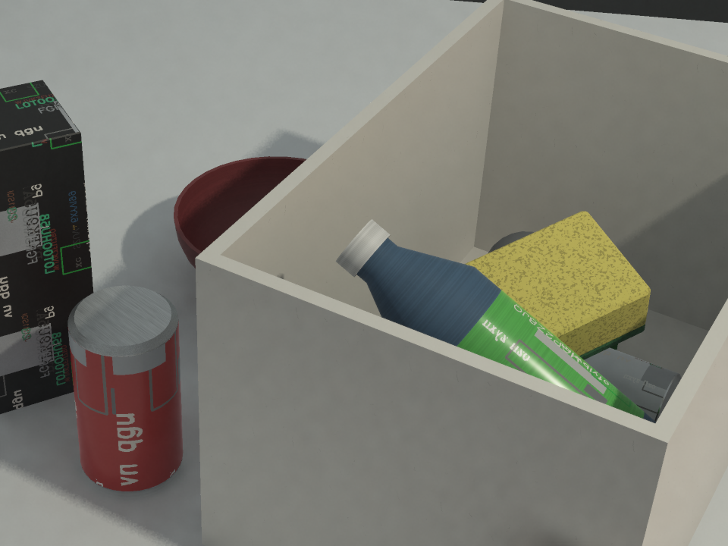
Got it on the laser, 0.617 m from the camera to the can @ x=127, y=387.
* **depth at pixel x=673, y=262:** 0.762 m
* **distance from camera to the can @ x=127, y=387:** 0.617 m
